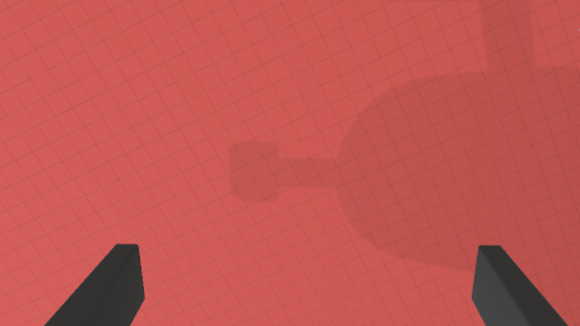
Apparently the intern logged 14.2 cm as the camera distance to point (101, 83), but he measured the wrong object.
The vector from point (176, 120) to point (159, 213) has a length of 4.1 cm.
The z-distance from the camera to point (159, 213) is 19.9 cm.
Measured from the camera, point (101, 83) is 18.1 cm away.
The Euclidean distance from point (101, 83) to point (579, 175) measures 19.1 cm.
